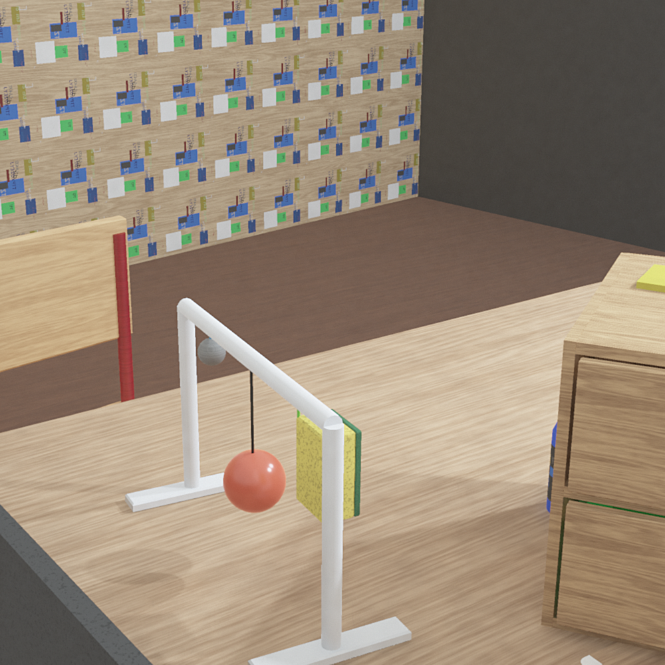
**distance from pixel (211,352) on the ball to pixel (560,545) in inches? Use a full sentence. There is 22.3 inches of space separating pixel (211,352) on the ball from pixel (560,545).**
Measured in 3D, the distance from pixel (211,352) on the ball to pixel (560,545) is 22.3 inches.

